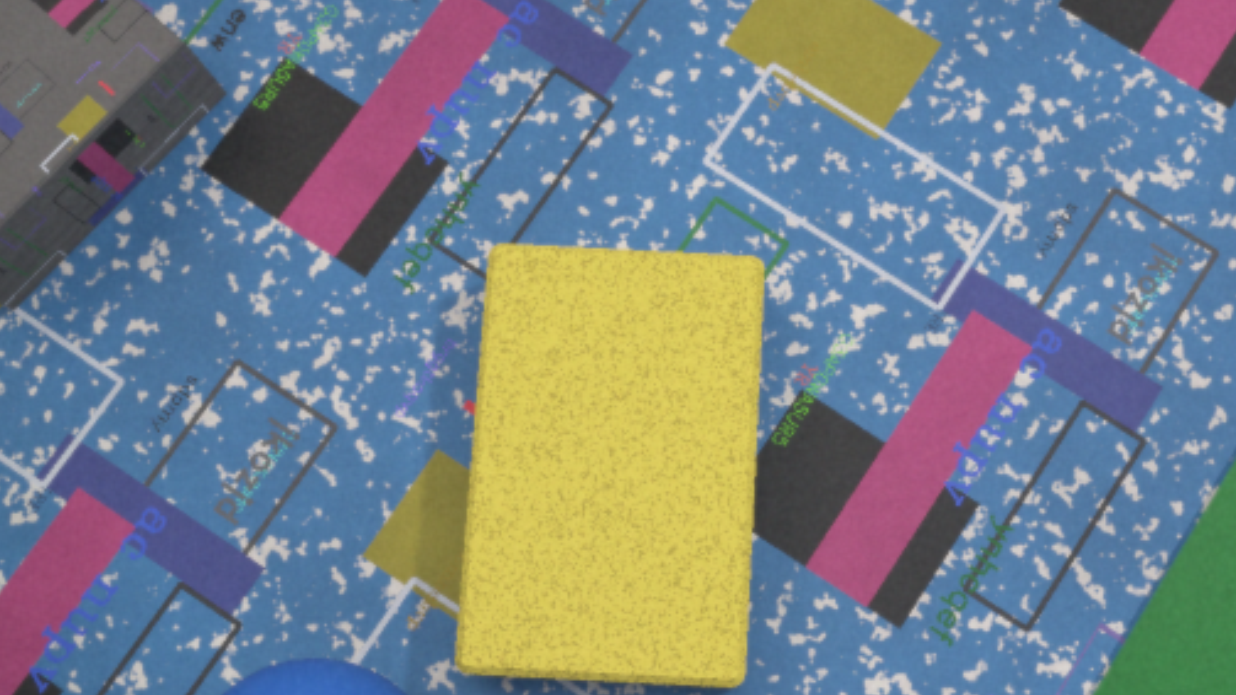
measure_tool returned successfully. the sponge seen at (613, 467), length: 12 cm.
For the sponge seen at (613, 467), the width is 7.7 cm.
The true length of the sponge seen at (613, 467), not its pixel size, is 12 cm.
